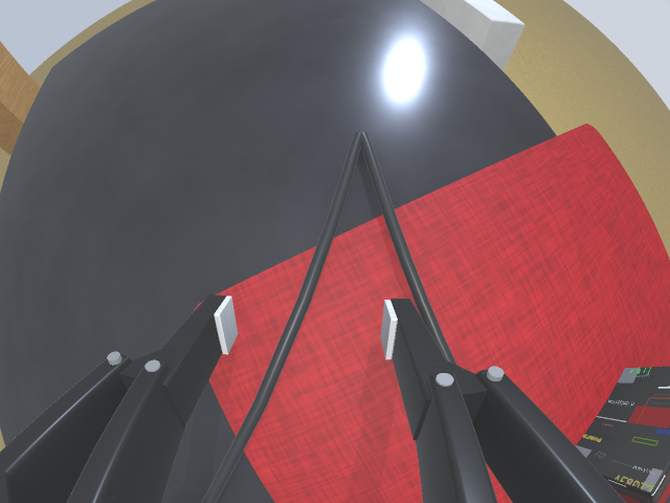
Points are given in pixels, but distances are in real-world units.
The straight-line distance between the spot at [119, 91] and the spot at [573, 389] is 399 mm.
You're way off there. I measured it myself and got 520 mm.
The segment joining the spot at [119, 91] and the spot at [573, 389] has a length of 520 mm.
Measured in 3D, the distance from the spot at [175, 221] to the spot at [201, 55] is 210 mm.
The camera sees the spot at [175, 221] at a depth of 178 mm.
